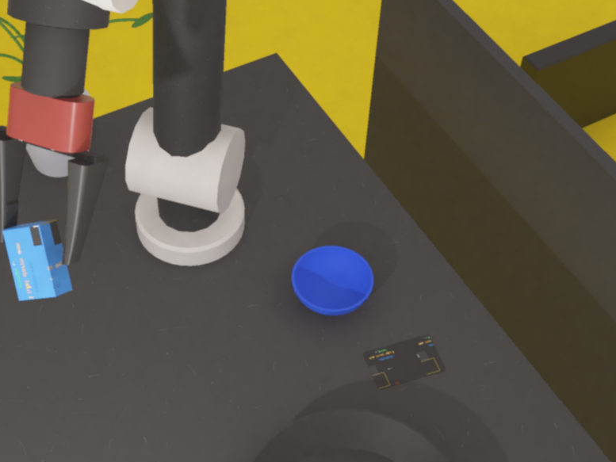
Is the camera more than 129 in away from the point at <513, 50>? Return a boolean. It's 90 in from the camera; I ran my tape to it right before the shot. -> False.
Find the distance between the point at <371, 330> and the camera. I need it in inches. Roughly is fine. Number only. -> 43
